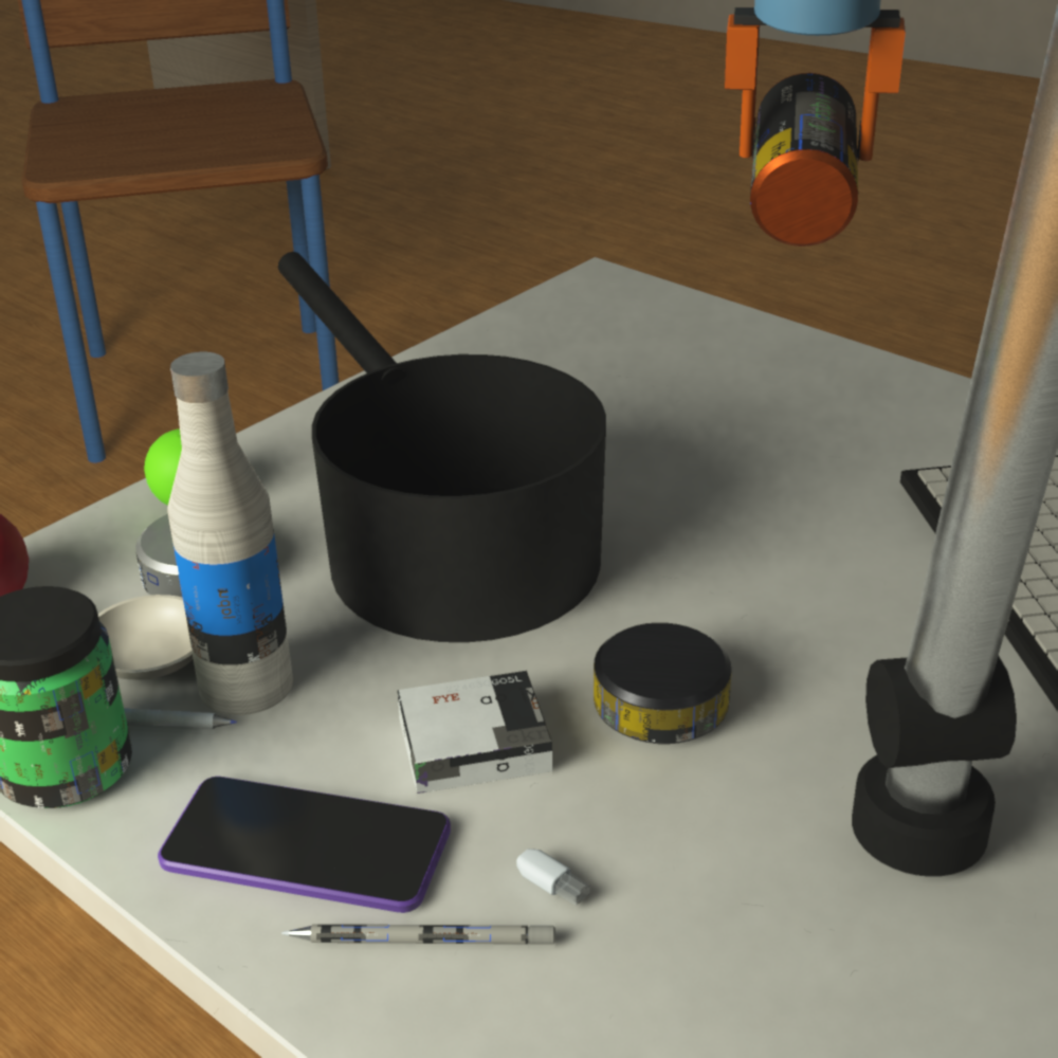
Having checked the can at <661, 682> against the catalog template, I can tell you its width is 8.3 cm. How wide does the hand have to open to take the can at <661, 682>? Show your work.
Physical span ≈ 8.3 cm (as stated)
Answer: 8.3 cm
